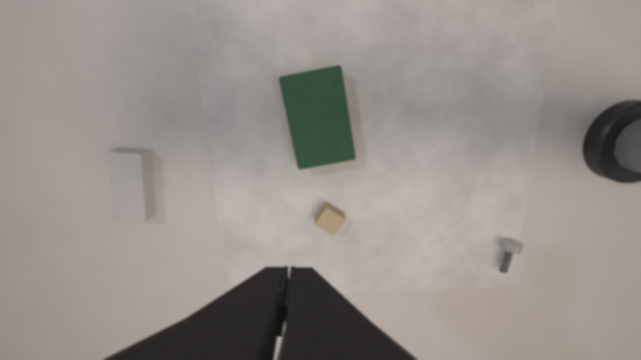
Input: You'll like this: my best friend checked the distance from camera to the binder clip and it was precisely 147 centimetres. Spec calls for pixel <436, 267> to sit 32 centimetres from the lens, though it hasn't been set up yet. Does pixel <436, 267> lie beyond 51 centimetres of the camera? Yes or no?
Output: no
